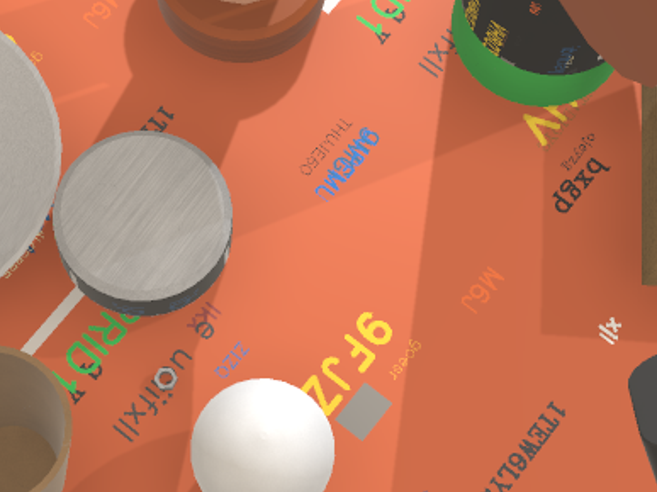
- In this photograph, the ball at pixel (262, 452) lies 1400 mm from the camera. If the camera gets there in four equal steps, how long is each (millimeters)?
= 350
